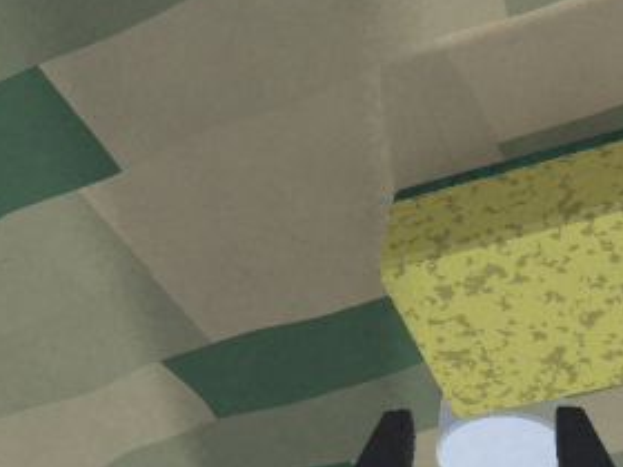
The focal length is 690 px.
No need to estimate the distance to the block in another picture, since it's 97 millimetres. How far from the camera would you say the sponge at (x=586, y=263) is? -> Its depth is about 175 millimetres.
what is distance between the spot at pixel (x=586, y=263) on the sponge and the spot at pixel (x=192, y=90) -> Approximately 126 millimetres.
